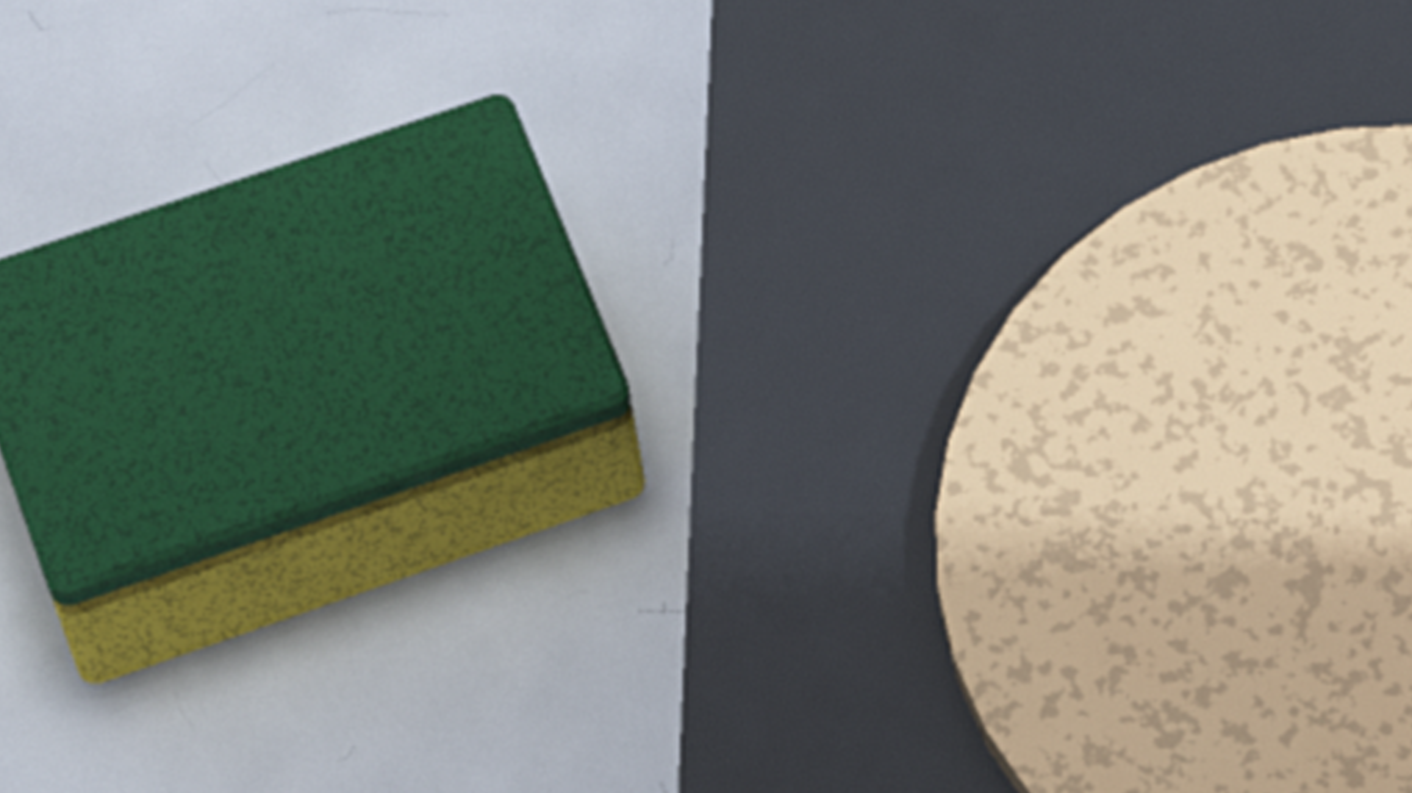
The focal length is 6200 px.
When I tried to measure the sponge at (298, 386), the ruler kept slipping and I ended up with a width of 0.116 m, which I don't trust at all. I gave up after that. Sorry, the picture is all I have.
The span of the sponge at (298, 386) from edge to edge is 0.088 m.
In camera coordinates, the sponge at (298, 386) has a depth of 0.905 m.
